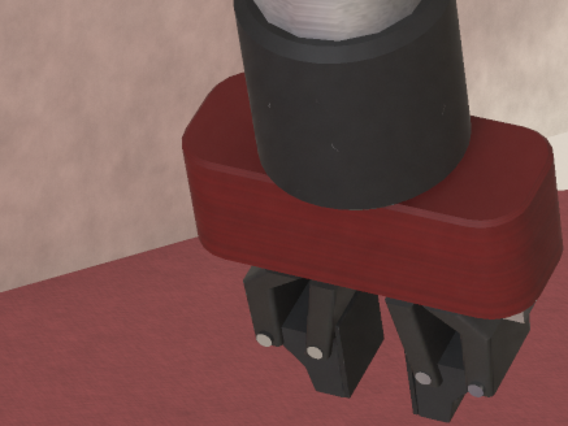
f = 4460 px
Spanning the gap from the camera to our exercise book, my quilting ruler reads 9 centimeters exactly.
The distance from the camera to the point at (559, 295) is 567.6 centimeters.
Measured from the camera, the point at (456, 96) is 112.5 centimeters away.
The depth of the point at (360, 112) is 110.6 centimeters.
